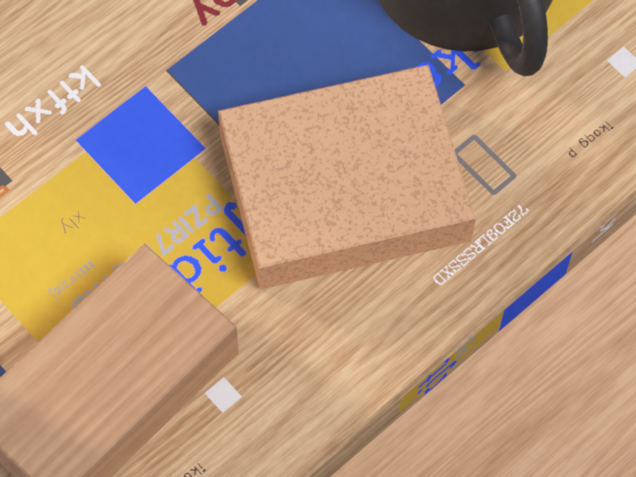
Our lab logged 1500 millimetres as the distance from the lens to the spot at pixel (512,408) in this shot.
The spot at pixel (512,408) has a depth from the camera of 1500 millimetres.
